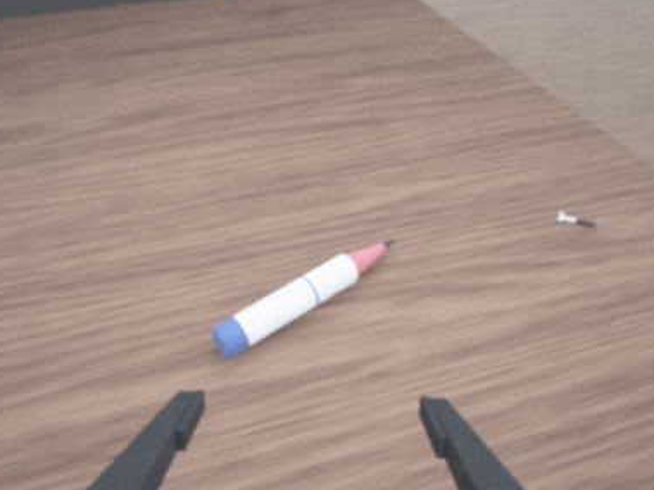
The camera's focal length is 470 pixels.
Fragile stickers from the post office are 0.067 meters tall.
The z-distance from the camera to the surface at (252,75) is 0.477 meters.
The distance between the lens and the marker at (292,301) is 0.246 meters.
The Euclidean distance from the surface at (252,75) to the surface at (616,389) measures 0.404 meters.
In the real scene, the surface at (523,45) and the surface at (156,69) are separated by 2.011 meters, point to point.
